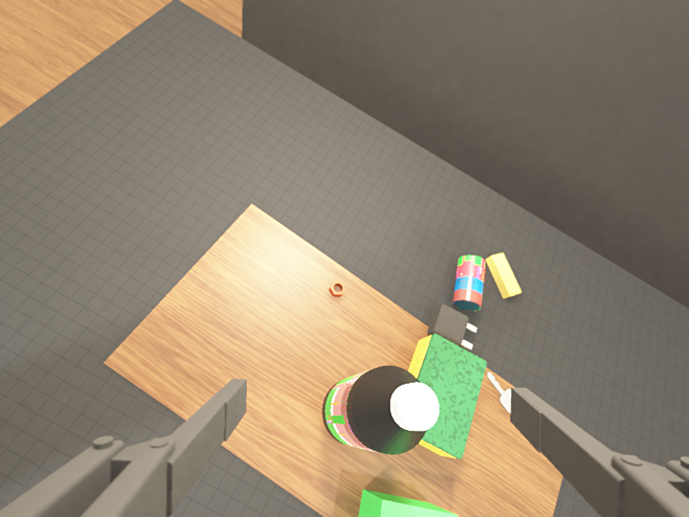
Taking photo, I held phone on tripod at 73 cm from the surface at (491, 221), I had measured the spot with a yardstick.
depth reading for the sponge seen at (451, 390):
53 cm
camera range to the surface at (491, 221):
73 cm
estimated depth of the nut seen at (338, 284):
59 cm
